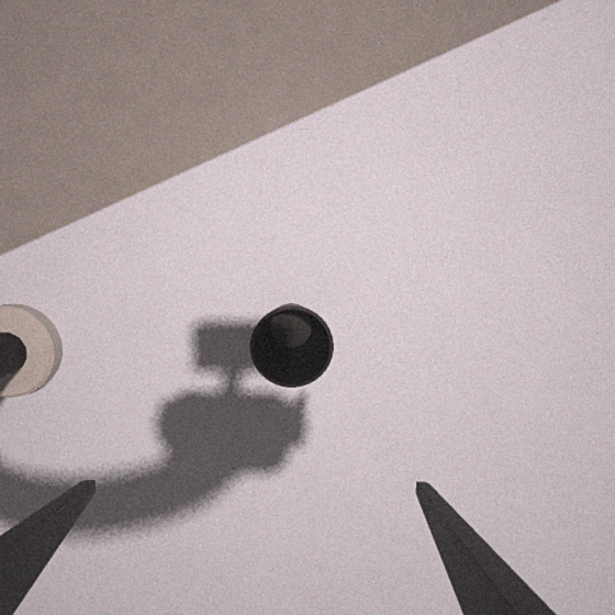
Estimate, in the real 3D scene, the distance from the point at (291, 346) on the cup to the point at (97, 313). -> 7.7 inches
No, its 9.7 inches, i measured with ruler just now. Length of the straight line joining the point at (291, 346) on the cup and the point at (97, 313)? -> 9.7 inches
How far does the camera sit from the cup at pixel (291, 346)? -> 23.4 inches
